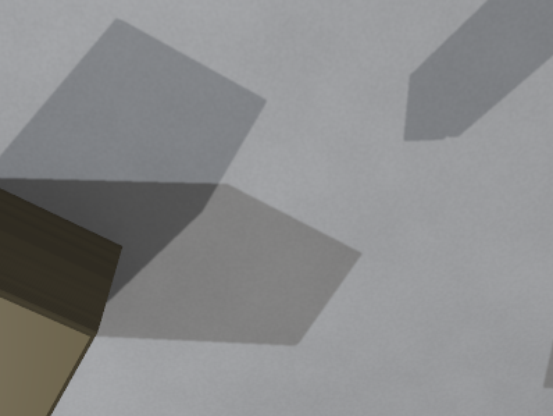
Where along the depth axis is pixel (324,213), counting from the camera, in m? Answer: About 0.137 meters.
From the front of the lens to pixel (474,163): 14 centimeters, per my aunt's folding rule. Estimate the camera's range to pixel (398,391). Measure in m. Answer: 0.161 meters.
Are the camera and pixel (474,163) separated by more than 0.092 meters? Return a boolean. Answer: True
